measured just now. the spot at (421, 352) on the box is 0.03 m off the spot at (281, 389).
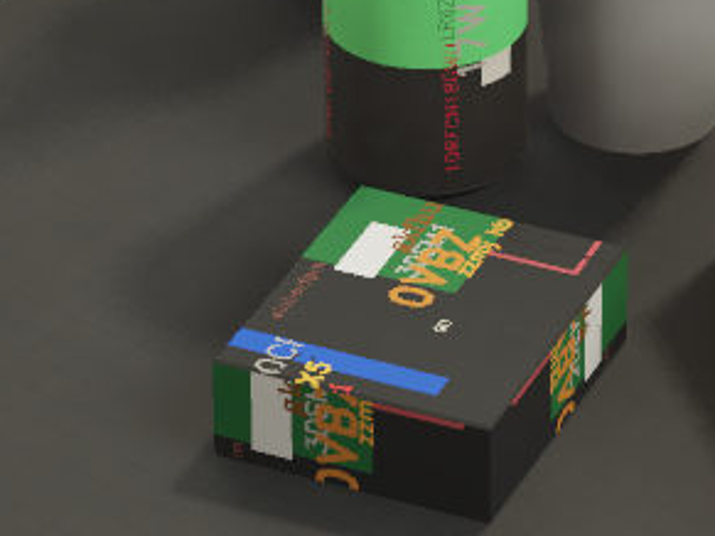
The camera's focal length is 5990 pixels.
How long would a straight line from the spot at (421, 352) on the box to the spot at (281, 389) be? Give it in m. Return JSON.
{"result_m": 0.03}

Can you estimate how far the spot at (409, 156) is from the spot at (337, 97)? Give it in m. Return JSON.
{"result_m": 0.02}

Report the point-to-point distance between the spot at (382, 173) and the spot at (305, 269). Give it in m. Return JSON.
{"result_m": 0.07}

